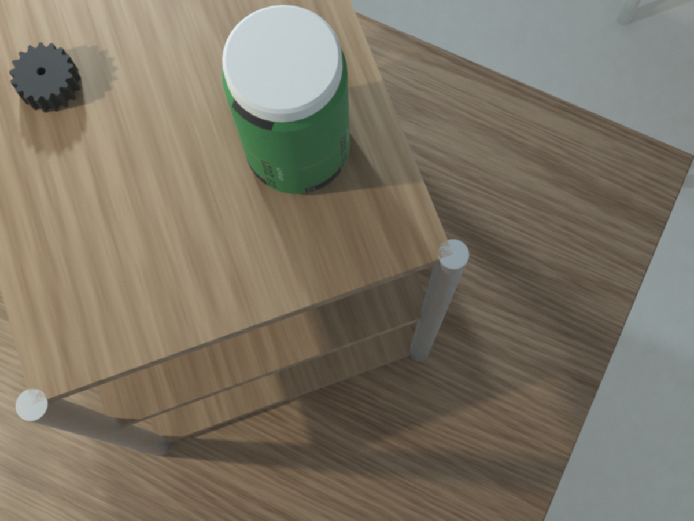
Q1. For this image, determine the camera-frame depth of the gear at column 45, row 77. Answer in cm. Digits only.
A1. 64.8

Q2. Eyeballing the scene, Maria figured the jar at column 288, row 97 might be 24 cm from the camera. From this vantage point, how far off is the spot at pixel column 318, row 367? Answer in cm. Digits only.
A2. 100.6

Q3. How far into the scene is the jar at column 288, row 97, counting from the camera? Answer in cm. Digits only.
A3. 51.7

